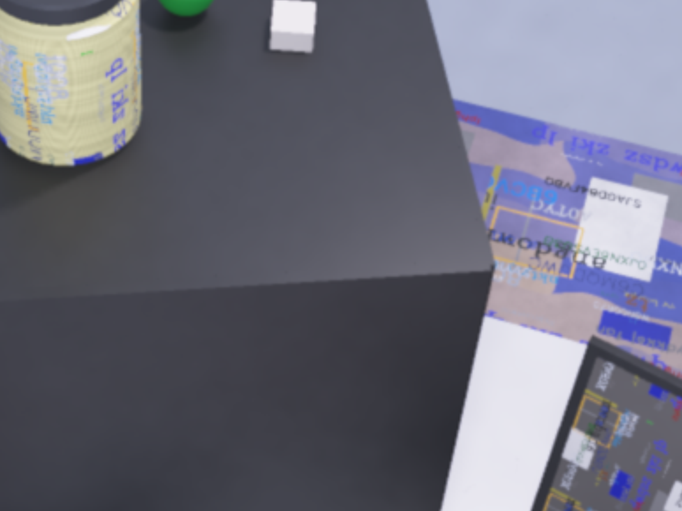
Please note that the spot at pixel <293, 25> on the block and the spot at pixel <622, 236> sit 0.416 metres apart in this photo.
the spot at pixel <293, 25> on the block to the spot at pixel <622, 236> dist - 0.416 metres
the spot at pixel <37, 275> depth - 0.766 metres
